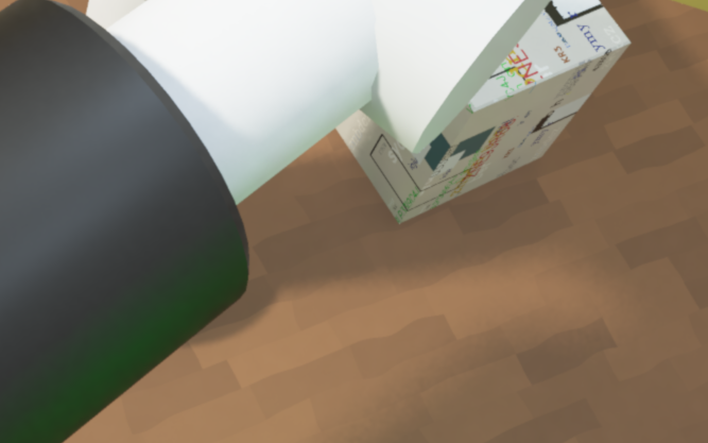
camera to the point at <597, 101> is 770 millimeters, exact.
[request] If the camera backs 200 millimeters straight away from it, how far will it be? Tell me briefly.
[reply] That would be 970 millimeters.
